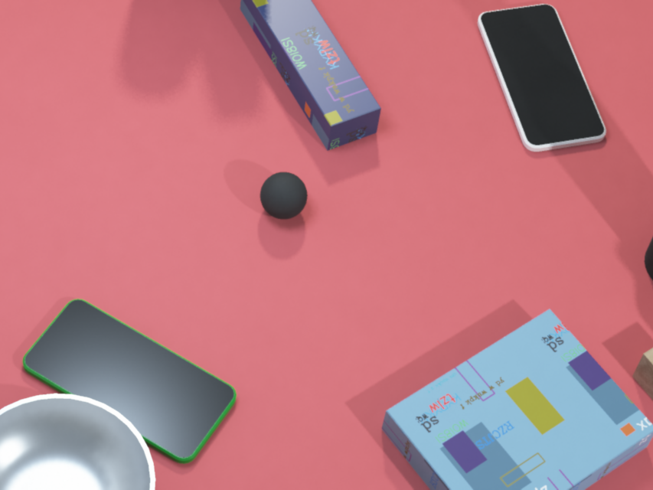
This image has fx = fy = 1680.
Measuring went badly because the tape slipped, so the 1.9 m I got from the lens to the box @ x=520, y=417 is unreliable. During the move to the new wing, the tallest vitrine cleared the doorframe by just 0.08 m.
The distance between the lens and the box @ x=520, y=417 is 1.3 m.
